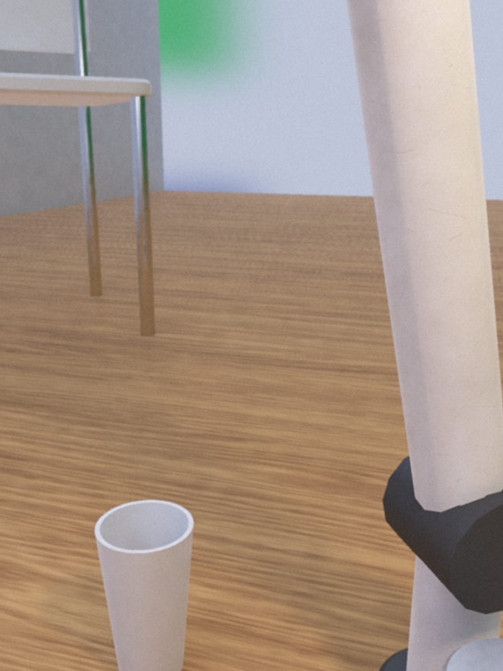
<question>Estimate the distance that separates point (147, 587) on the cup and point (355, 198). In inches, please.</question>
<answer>162.6</answer>
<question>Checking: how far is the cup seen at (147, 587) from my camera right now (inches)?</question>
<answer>17.2</answer>
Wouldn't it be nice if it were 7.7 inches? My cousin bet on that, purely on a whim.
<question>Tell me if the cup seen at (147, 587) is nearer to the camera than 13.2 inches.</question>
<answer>No.</answer>
